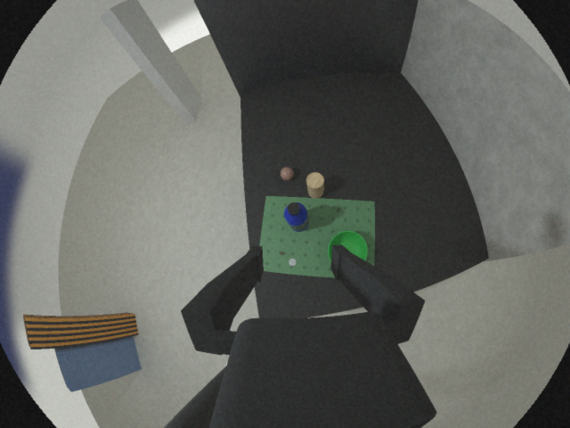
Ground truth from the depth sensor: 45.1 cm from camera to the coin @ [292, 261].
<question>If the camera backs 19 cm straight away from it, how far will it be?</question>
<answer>64.1 cm</answer>
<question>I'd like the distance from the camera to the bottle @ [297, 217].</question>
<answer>roughly 38.2 cm</answer>
